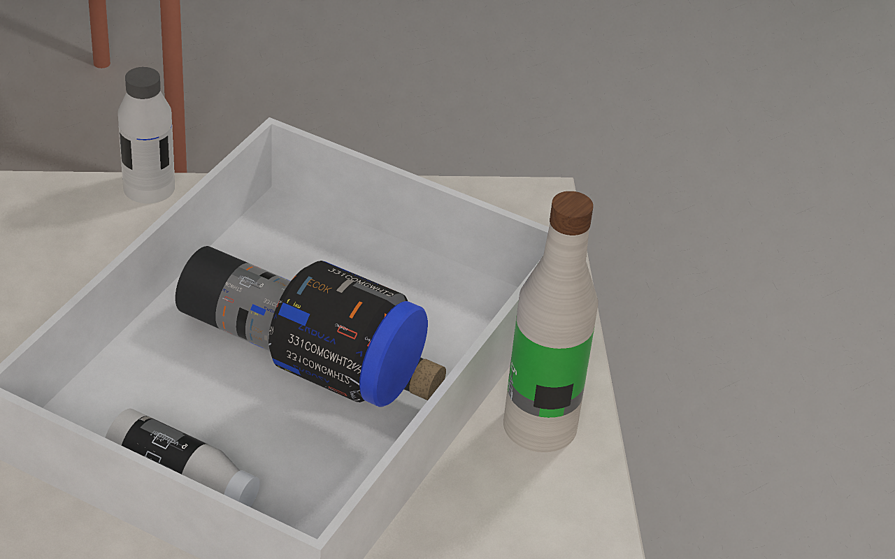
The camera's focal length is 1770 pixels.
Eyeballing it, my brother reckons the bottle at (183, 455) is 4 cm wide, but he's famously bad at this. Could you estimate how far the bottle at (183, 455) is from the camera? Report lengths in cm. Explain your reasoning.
Actual size ≈ 2.9 cm
Edge pixels: (177, 472), (194, 438)
Size in the image = √((194 - 177)² + (472 - 438)²) = 38 px
Depth = focal length · actual size / size in the image = 1770 · 2.9 / 38 = 135.1 cm
